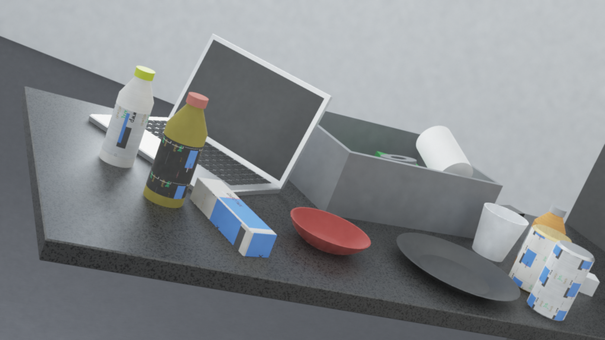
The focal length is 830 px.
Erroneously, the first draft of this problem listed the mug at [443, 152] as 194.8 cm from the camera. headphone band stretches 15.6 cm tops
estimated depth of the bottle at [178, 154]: 118 cm
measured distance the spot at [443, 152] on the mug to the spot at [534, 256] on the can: 27.7 cm
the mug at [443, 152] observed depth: 159.2 cm
